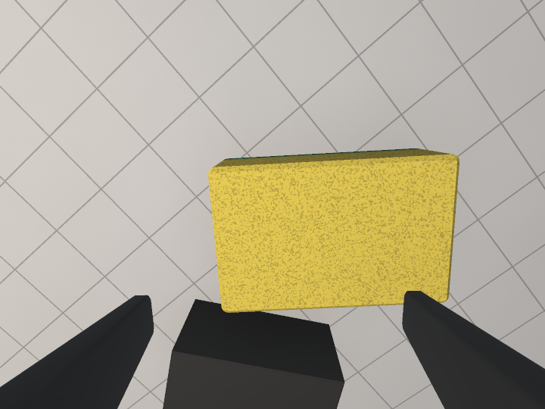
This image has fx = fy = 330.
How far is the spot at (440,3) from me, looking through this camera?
0.152m
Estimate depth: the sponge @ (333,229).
0.138m
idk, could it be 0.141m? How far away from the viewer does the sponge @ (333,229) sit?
0.138m
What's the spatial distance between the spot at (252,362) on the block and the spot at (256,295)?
0.031m
